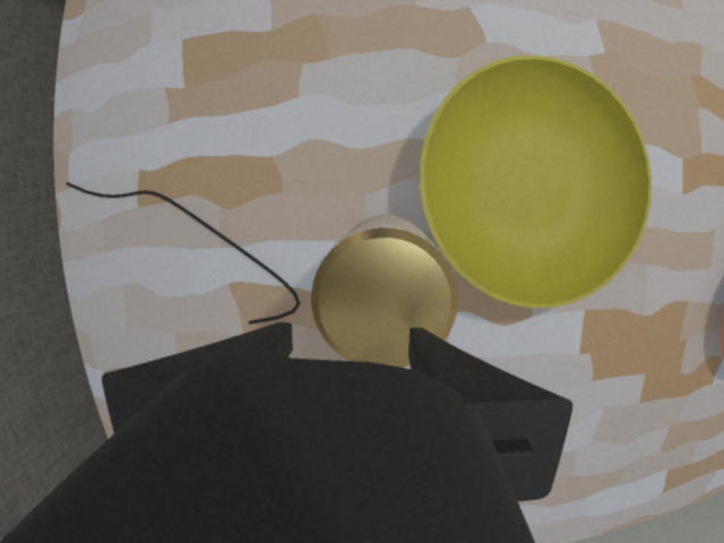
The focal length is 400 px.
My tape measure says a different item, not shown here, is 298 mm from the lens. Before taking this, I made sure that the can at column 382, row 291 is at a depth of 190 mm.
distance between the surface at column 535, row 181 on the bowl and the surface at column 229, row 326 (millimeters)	295
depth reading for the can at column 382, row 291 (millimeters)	190
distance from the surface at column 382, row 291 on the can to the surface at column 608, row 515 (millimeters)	460
